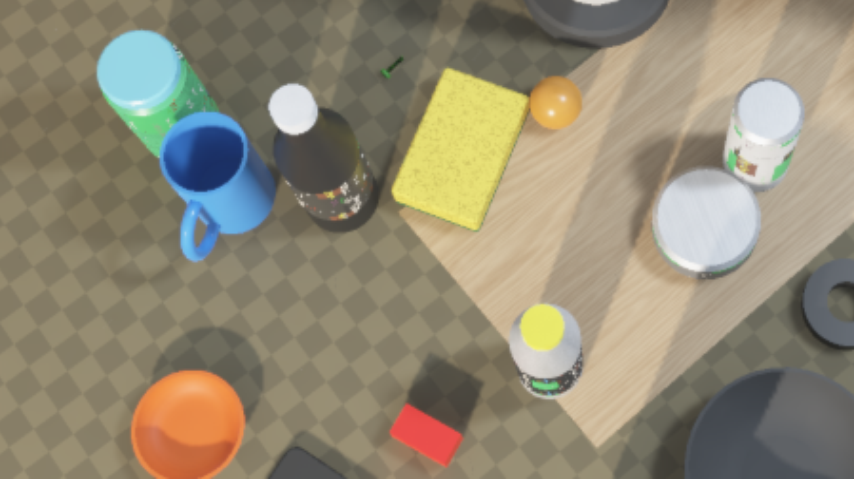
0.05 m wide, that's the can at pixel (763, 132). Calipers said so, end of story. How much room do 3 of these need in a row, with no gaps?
Going by the figure you gave, it's 0.15 m.

